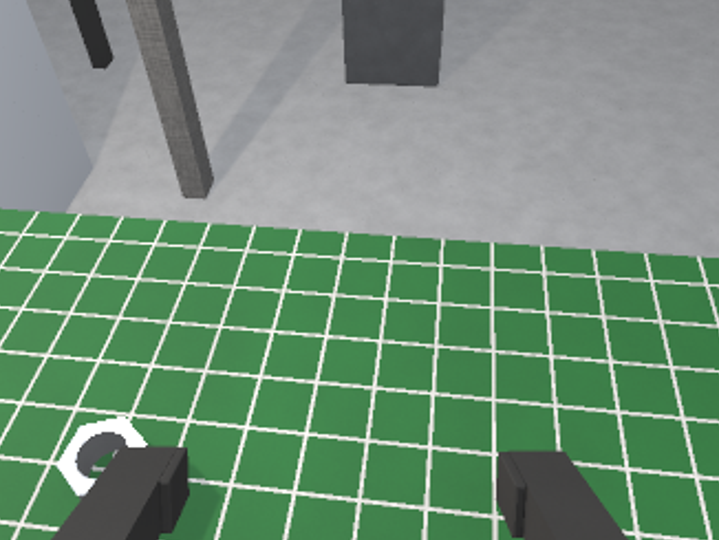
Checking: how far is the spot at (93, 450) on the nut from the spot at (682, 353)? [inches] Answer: 6.5 inches.
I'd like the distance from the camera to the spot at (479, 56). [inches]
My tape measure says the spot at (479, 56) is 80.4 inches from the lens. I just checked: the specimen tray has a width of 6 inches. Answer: 80.4 inches.
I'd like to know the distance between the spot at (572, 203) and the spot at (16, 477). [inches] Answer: 60.4 inches.
